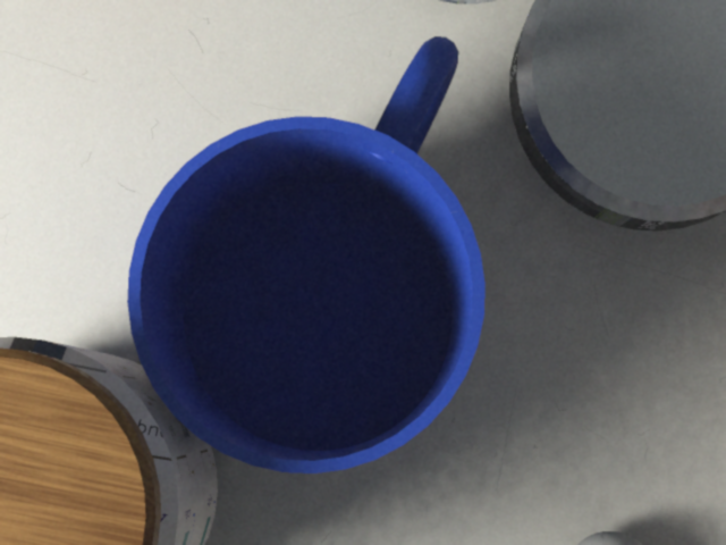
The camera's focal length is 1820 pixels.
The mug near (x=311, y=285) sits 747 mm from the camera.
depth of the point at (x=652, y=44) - 711 mm
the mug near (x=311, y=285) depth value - 747 mm
